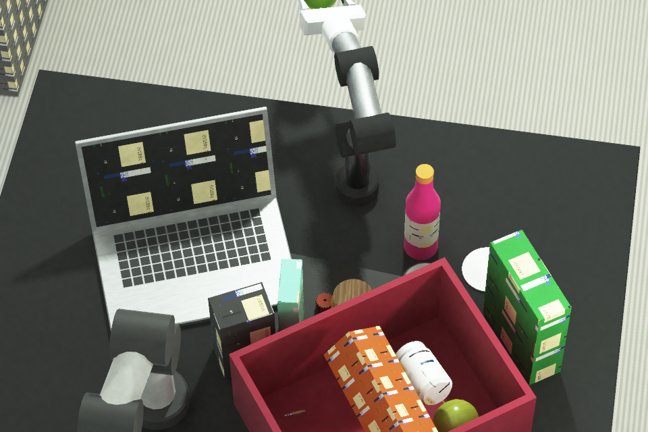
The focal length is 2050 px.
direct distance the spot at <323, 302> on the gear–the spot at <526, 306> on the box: 0.4 m
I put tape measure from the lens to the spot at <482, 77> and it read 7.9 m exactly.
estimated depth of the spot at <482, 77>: 7.9 m
